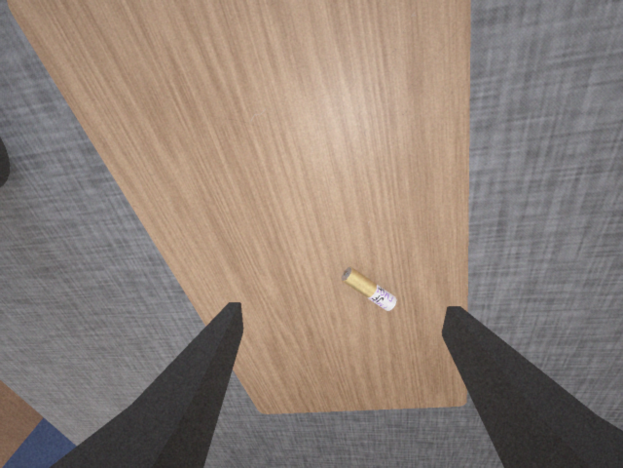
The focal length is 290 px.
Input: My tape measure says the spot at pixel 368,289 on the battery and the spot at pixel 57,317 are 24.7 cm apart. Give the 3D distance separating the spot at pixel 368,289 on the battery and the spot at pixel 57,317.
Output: Going straight from the spot at pixel 368,289 on the battery to the spot at pixel 57,317 covers 24.7 cm.
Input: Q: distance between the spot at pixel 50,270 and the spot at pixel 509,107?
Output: The straight-line distance between the spot at pixel 50,270 and the spot at pixel 509,107 is 29.4 cm.
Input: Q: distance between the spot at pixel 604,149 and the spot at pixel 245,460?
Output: The direct distance between the spot at pixel 604,149 and the spot at pixel 245,460 works out to 42.2 cm.
